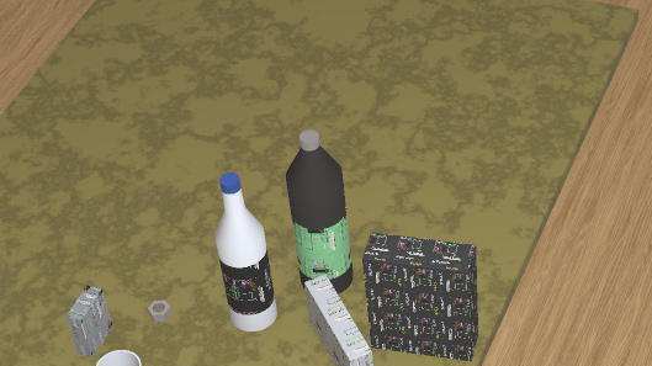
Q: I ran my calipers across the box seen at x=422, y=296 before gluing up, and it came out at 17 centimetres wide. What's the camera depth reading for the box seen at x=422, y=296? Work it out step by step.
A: Physical size = 17.0 cm (from the question)
Endpoints: (365, 289), (477, 303)
Size in the image = sqrt((477 - 365)^2 + (303 - 289)^2) = 113 px
Focal length: about 1590 px
Depth = focal length * physical size / size in the image = 1590 * 17.0 / 113 = 239.2 cm
